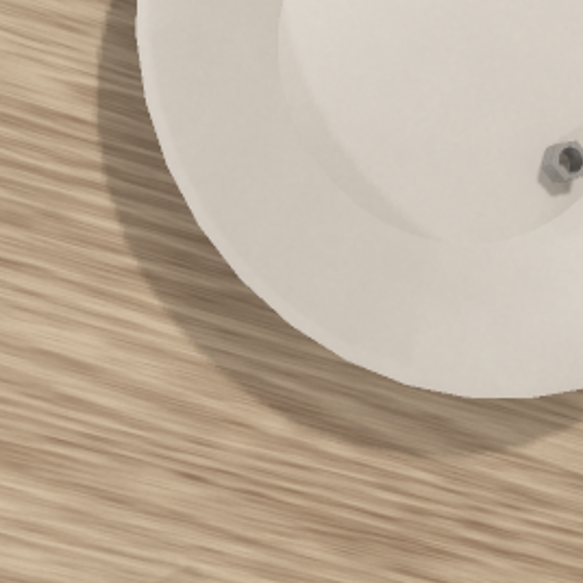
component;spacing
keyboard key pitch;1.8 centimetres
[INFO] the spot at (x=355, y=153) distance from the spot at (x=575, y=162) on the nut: 5.9 centimetres
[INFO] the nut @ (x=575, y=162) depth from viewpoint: 22.3 centimetres
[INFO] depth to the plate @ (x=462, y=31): 21.8 centimetres
